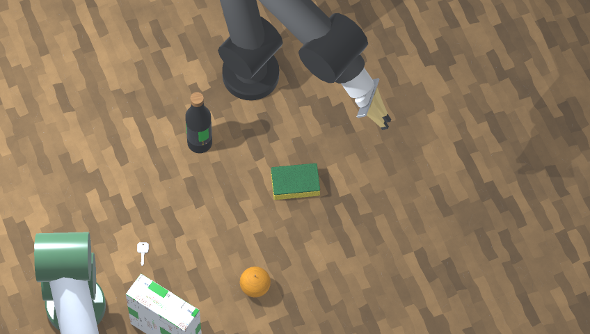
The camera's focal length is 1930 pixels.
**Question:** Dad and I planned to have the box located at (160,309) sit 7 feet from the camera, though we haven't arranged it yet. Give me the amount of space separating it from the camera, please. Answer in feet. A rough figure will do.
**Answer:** 14 feet

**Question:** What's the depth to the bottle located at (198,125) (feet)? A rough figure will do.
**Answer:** 15 feet

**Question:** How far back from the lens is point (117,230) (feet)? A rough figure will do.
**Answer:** 15 feet

